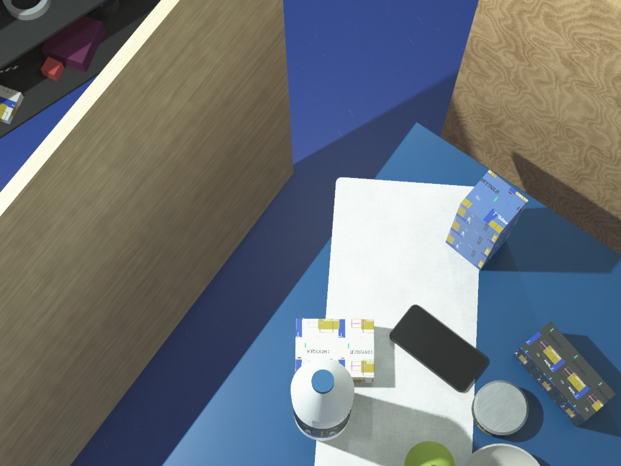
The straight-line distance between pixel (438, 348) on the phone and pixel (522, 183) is 0.6 m.
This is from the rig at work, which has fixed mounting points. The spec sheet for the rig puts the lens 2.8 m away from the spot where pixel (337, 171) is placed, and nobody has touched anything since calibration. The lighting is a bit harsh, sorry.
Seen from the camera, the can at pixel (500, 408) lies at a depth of 1.8 m.
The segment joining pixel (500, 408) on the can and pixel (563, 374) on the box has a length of 0.1 m.
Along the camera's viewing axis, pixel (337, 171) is 2.8 m out.
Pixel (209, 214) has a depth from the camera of 2.4 m.
